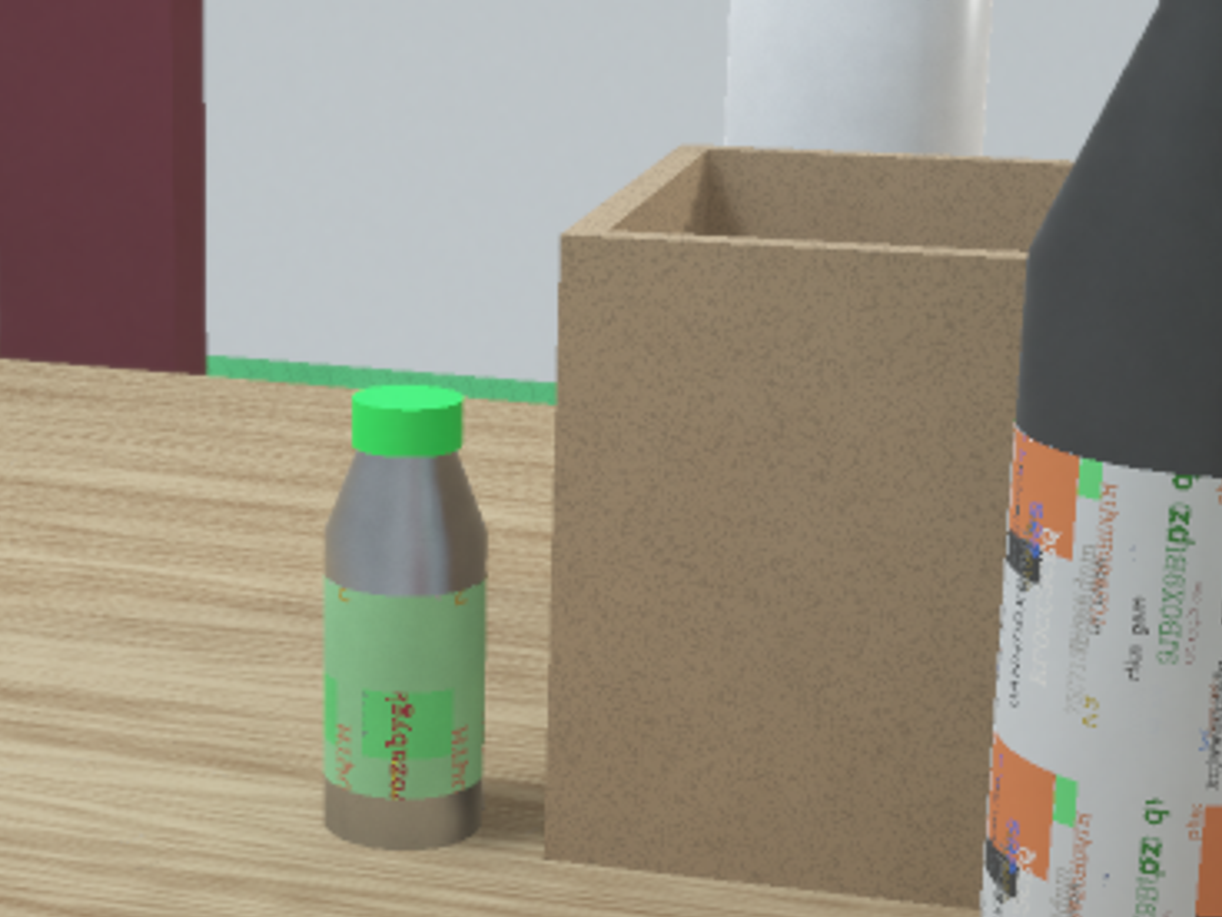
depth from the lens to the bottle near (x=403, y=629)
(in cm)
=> roughly 66.7 cm
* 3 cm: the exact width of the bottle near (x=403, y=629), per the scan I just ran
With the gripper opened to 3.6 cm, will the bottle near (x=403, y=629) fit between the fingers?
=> yes
